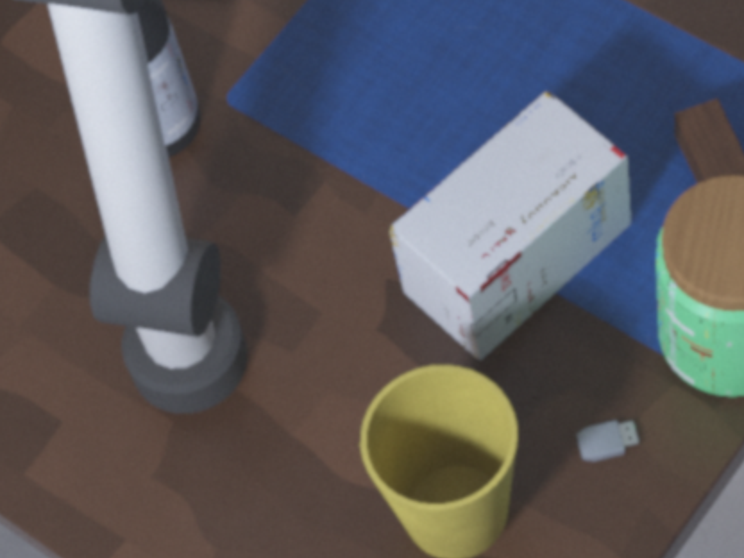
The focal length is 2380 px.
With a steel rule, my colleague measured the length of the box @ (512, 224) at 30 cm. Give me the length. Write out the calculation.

True size ≈ 30.0 cm, as given
No estimate is needed, so the answer is 30.0 cm.
